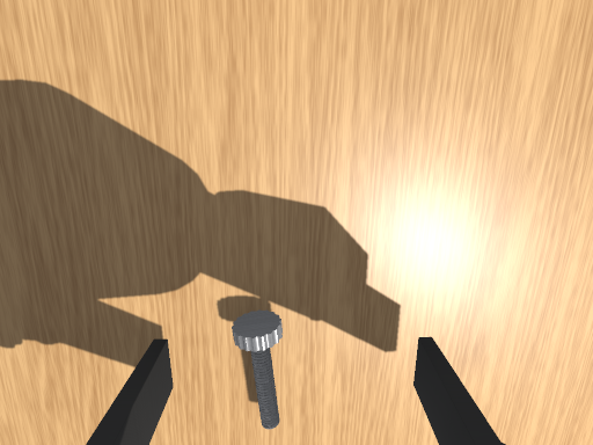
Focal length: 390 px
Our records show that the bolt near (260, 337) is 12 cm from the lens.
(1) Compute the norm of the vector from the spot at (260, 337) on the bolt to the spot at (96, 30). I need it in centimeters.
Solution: 9.9 cm
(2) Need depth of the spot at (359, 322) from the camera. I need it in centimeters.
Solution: 14.1 cm
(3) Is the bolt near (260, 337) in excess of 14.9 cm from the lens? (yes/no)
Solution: no
